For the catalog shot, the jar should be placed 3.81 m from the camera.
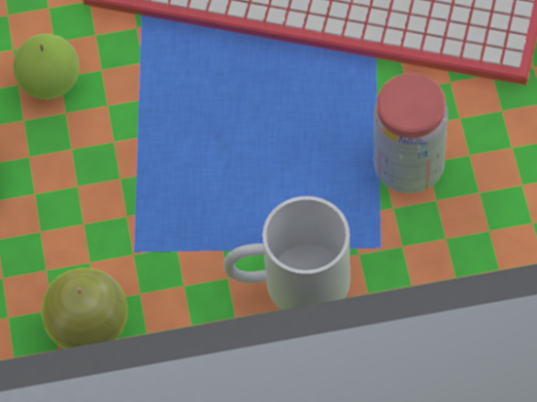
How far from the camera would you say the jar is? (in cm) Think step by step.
True span ≈ 6.4 cm
Opposite edges: (374, 133), (446, 133)
Span in pixels = 446 − 374 = 72 px
Focal length ≈ 2240 px
Distance from the camera = focal length × true span / span in pixels = 2240 × 6.4 / 72 = 199.1 cm
